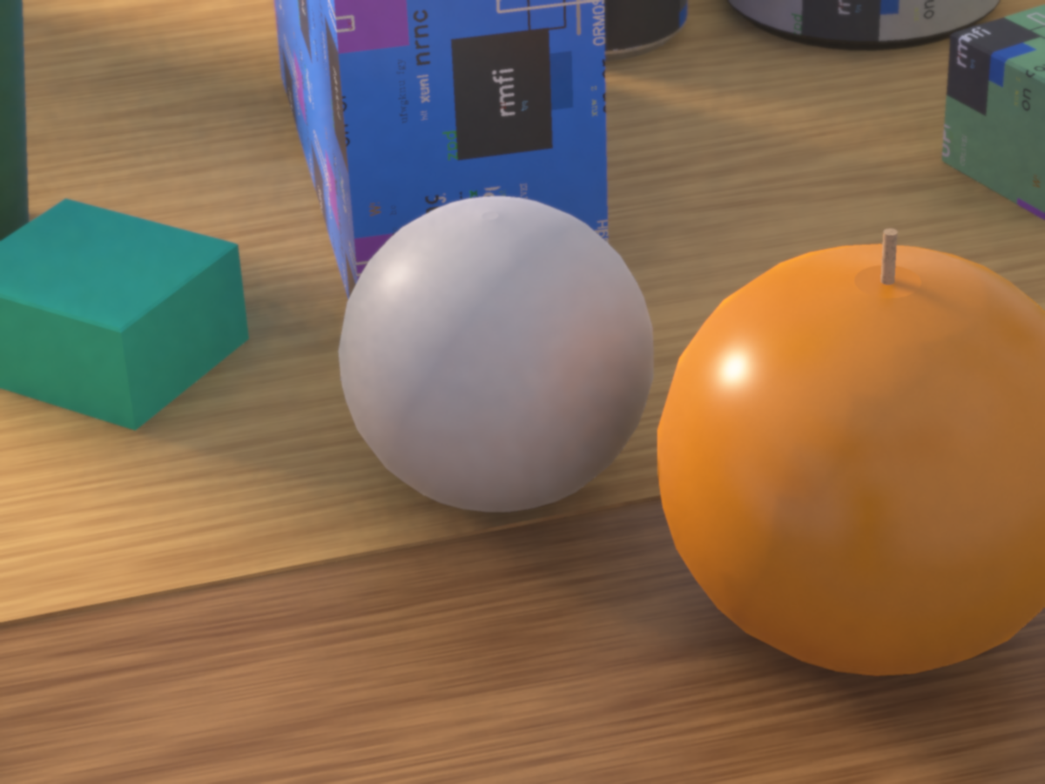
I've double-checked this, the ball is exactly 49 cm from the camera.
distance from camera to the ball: 49 cm
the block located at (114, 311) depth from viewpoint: 56 cm
